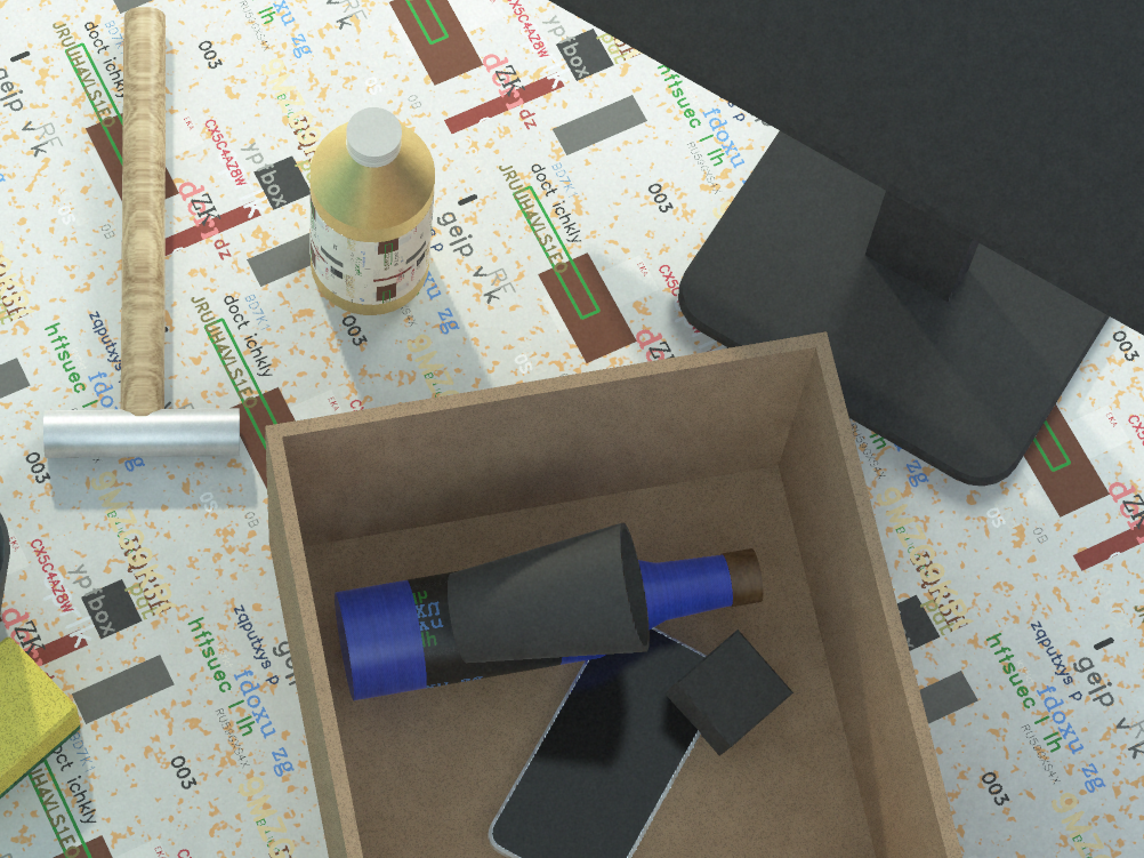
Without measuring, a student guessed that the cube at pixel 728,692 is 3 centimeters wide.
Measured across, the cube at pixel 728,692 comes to 5 centimeters.
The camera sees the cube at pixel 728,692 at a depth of 194 centimeters.
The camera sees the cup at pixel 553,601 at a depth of 188 centimeters.
